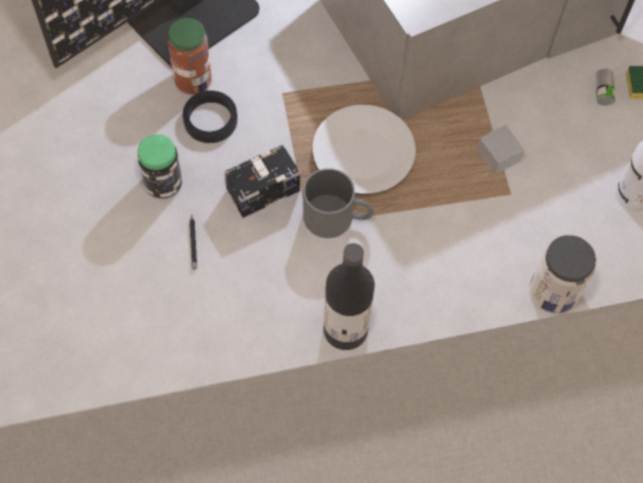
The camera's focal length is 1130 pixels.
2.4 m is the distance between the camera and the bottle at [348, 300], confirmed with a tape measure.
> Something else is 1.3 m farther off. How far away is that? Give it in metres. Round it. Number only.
3.7
